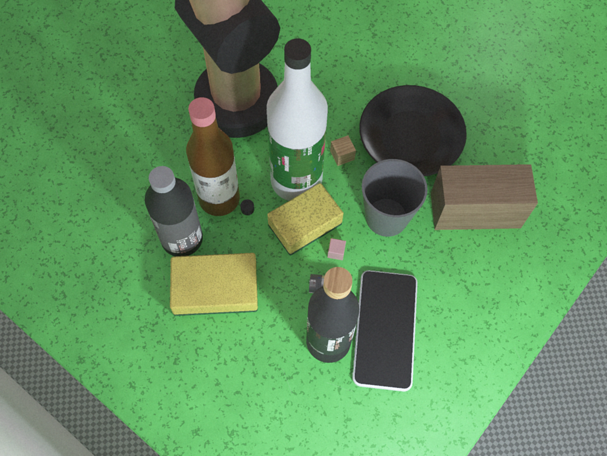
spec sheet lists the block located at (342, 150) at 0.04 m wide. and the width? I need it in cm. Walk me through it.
Actual span ≈ 4.0 cm, as given
So the width is 4.0 cm.
